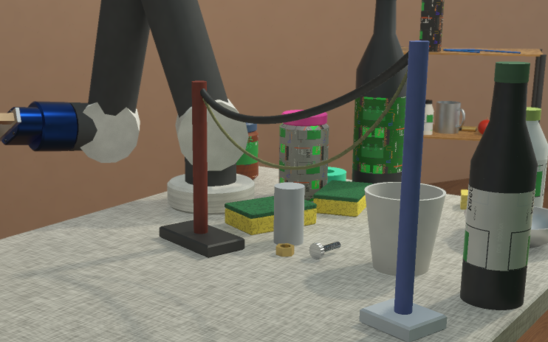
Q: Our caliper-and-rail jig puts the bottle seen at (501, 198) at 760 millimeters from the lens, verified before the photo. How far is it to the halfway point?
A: 380 millimeters
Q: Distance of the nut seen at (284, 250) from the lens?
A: 929 millimeters
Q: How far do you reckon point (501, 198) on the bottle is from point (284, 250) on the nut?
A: 268 millimeters
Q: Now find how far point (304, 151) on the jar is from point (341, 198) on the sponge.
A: 100 millimeters
